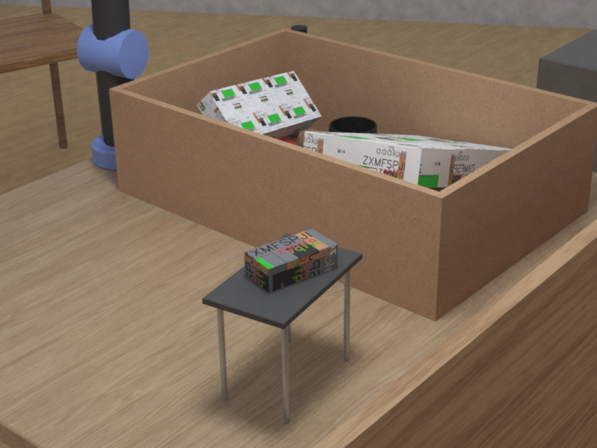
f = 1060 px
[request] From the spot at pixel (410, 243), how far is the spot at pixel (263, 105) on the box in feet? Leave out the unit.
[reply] 1.3
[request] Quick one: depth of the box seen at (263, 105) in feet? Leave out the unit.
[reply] 5.2
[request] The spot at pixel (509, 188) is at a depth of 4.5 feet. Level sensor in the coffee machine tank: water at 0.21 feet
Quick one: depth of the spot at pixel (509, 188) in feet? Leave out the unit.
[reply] 4.5
